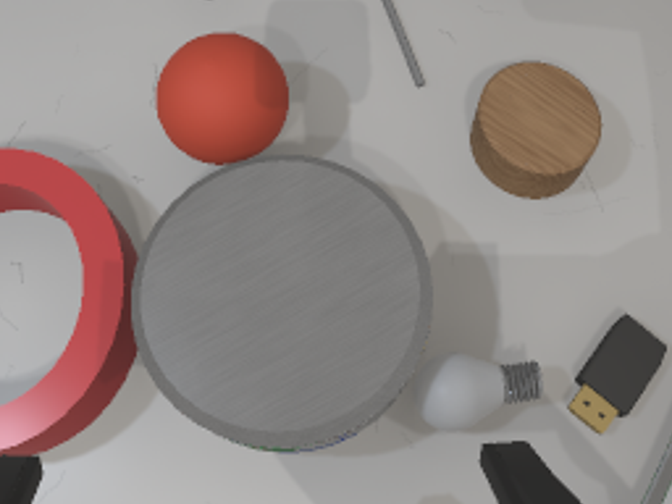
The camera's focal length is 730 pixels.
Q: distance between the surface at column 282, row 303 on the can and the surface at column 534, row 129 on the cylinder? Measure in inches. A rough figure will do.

~4 inches

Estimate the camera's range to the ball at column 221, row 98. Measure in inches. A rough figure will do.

~8 inches

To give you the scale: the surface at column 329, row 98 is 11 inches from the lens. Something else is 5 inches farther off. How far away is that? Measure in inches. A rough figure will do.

16 inches

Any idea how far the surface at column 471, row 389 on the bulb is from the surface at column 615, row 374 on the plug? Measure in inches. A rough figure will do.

~2 inches

